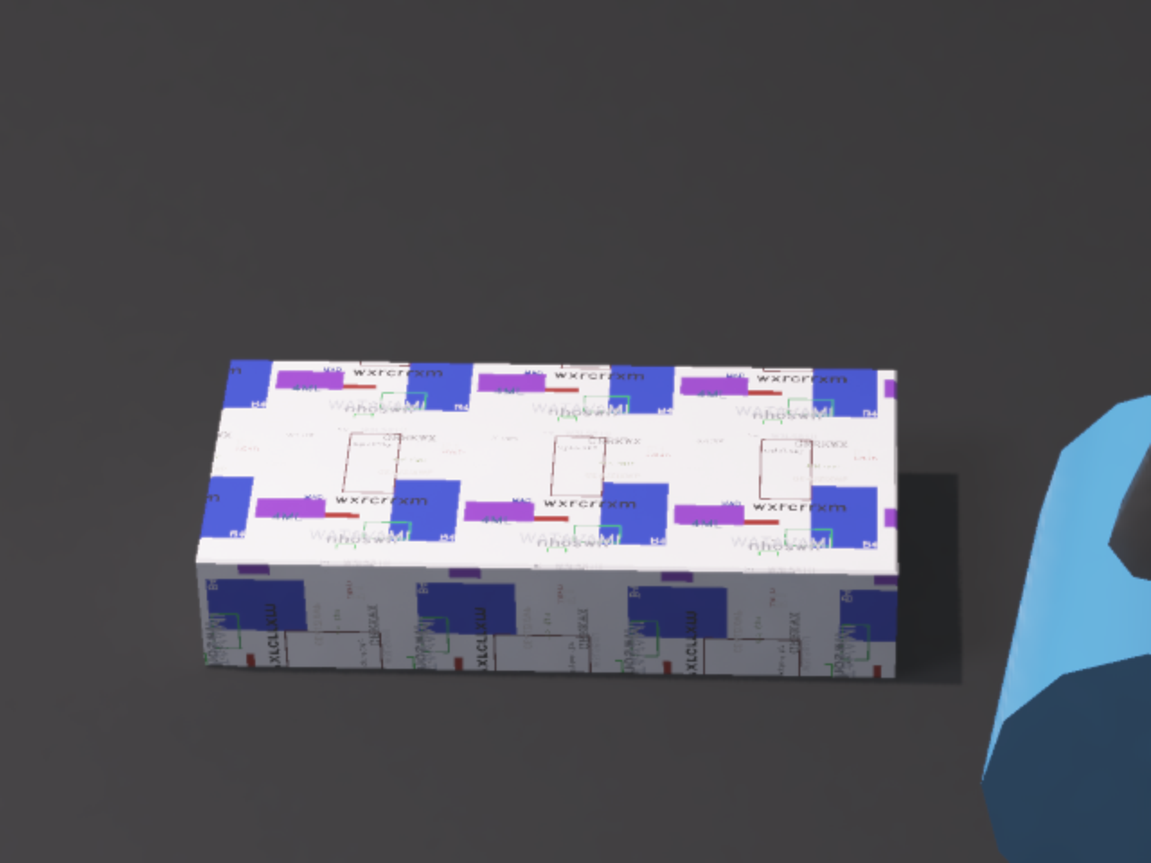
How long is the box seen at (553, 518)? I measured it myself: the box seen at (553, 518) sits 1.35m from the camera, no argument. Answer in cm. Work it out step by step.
Distance from the camera = 135.0 cm (your figure)
Opposite edges: (206, 513), (897, 524)
Span in the image = √((897 − 206)² + (524 − 513)²) = 691 px
Focal length ≈ 4680 px
Physical span = distance from the camera × span in the image / focal length = 135.0 × 691 / 4680 = 19.9 cm
